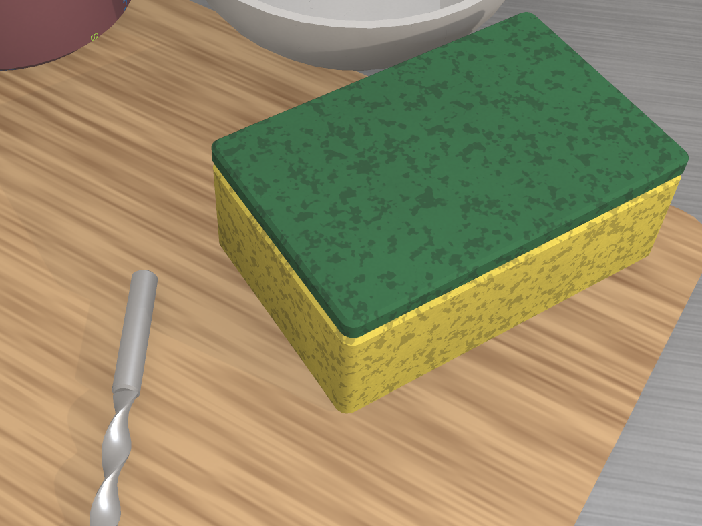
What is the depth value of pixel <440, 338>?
26.2 centimeters
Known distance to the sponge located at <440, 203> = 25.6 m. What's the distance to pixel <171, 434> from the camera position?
26 centimeters
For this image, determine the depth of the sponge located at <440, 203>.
That 25.6 m doesn't fit this picture. I'd estimate 25.6 centimeters.
